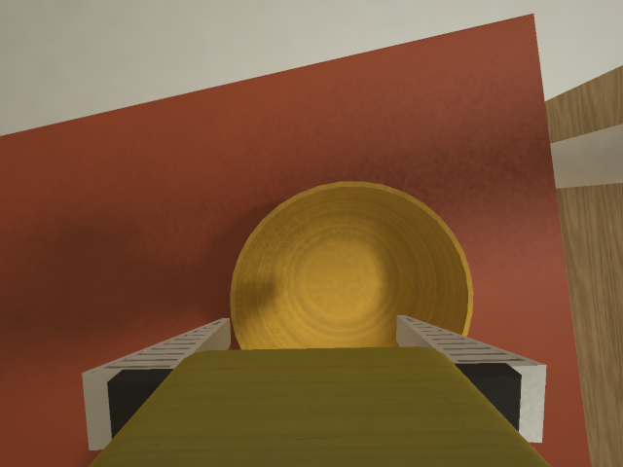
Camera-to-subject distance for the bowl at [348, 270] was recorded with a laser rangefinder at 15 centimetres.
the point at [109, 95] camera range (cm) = 77.4
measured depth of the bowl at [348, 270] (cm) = 15
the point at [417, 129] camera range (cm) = 14.5
